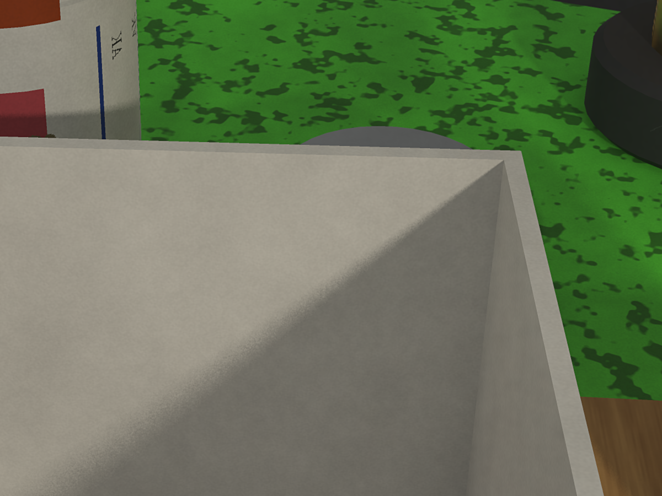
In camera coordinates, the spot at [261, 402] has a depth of 39.5 cm.
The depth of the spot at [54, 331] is 38.2 cm.
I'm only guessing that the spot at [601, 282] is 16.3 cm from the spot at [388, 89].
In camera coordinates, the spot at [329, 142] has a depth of 53.6 cm.
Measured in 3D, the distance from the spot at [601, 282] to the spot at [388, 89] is 16.4 cm.
